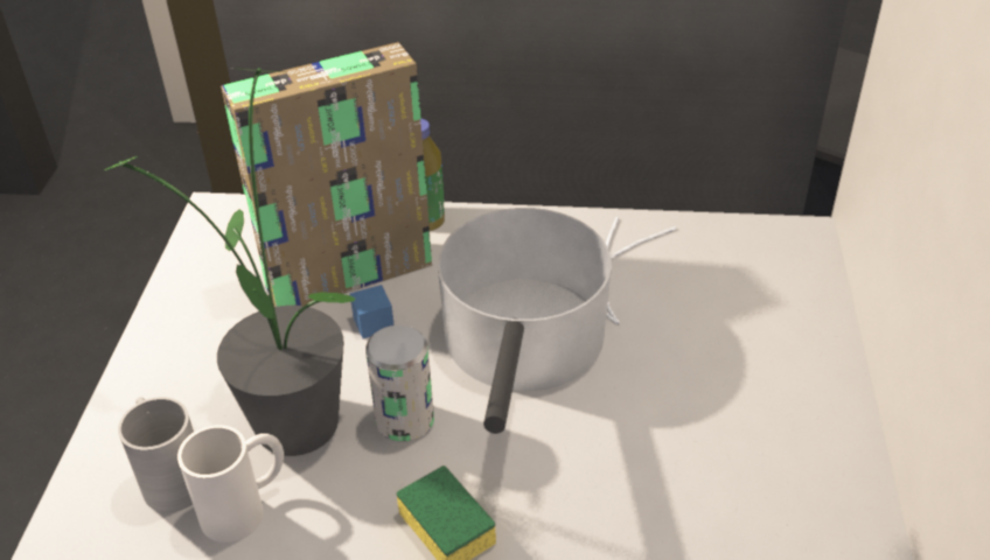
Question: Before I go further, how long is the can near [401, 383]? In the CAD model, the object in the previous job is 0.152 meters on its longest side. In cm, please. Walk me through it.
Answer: Distance from the camera ≈ 116.1 cm
Opposite edges: (394, 325), (406, 442)
Apparent span = √((406 − 394)² + (442 − 325)²) = 118 px
Focal length ≈ 1080 px
Real span = distance from the camera × apparent span ÷ focal length = 116.1 × 118 ÷ 1080 = 12.7 cm
